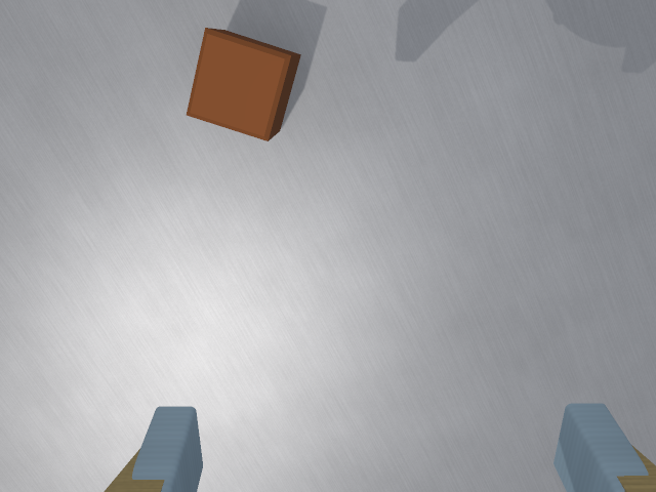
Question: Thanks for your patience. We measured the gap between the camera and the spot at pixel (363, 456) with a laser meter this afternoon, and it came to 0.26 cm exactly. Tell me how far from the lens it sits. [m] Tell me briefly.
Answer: About 0.26 m, going by the photo. Is 0.26 cm a typo?

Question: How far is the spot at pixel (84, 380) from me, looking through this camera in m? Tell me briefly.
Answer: About 0.259 m.

